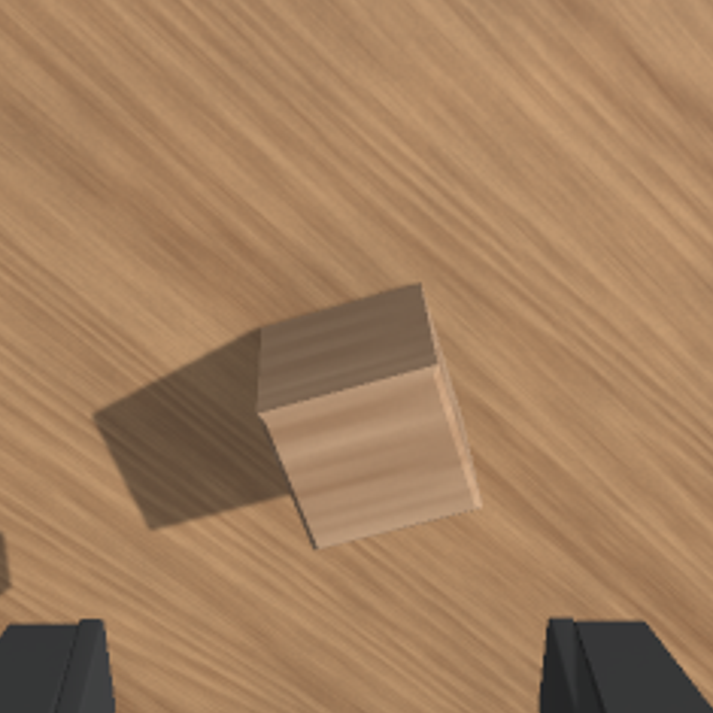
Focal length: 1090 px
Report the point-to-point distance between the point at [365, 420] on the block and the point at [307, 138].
40 millimetres
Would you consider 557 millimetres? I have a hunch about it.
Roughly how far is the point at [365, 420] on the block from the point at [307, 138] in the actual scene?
40 millimetres
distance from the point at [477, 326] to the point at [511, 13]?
48 millimetres
